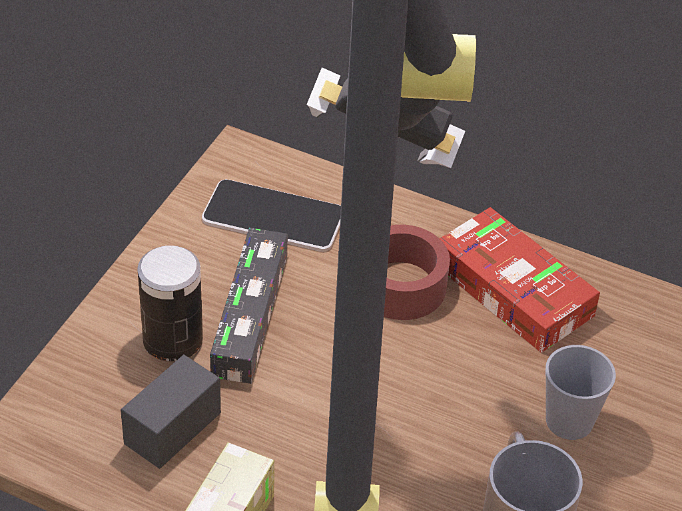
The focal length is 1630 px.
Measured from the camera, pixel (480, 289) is 1.84 metres away.
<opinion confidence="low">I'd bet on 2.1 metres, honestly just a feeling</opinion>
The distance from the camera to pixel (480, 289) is 1.84 metres.
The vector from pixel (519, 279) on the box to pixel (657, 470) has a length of 0.27 metres.
